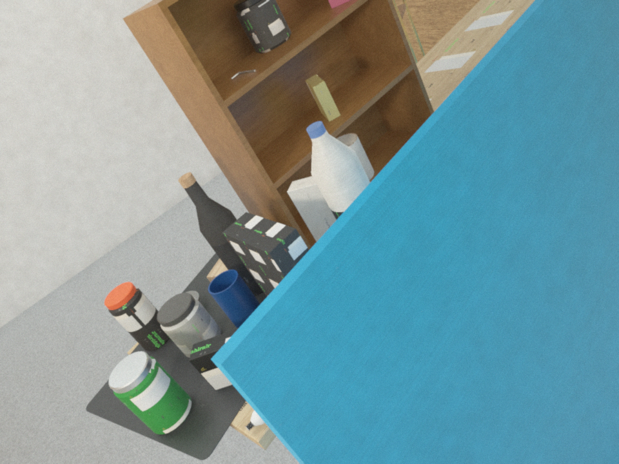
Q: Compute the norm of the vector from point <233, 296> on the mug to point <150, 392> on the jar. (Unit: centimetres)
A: 23.2cm.
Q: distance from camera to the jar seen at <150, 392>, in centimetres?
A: 90.3cm.
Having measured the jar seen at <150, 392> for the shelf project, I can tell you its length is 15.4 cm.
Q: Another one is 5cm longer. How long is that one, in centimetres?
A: 20.4cm.
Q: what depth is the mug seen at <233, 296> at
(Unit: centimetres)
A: 103.5cm.
